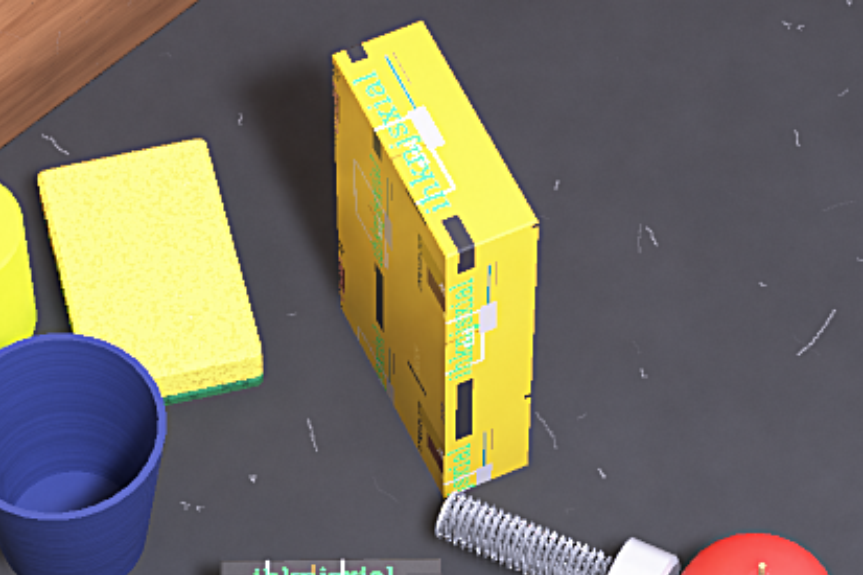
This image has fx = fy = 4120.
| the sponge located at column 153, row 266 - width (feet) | 0.2 |
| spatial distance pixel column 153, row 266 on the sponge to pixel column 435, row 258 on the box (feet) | 0.6 |
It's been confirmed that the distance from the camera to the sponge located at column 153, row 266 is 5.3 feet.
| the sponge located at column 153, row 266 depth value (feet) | 5.3 |
